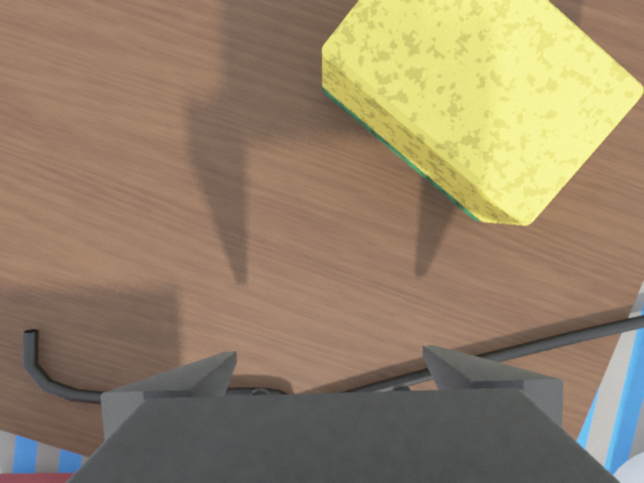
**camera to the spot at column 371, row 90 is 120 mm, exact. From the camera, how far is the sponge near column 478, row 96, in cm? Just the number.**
12

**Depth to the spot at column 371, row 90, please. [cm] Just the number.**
12

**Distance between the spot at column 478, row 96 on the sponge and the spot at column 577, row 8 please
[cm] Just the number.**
8.4

